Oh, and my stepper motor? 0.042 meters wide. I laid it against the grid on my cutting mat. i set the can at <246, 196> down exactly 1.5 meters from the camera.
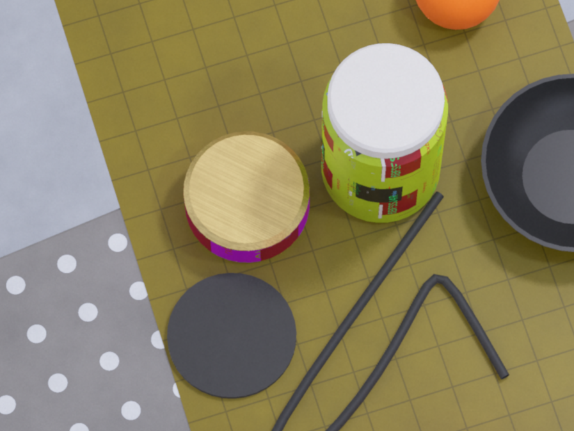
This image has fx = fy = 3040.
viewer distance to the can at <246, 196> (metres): 1.5
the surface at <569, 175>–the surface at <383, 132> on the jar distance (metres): 0.14
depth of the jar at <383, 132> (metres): 1.43
